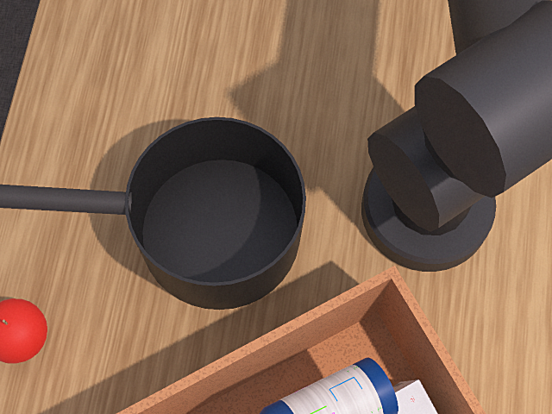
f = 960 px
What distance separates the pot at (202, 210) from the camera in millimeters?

About 996 millimetres.

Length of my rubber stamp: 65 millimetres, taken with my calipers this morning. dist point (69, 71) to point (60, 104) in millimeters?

About 42 millimetres.

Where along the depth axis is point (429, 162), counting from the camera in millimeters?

About 797 millimetres.

